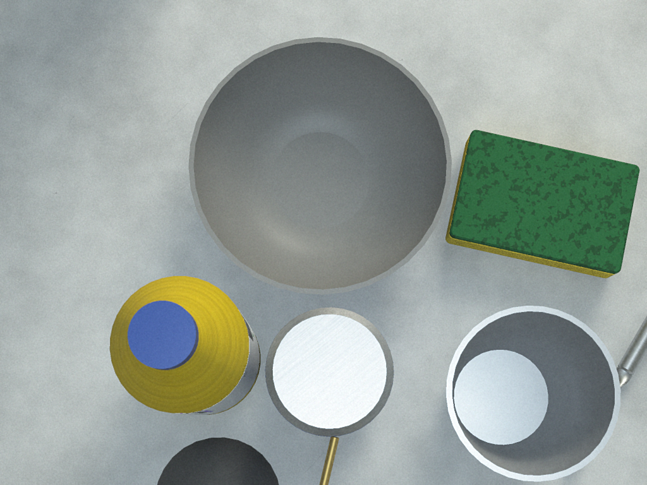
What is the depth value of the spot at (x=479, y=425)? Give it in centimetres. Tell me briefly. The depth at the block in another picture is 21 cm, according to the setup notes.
Looks like 71 centimeters.
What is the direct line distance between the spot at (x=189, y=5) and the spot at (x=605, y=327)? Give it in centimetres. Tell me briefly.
~33.3 centimeters
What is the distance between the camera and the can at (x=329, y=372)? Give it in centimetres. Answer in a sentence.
I'd say 59.7 centimeters.
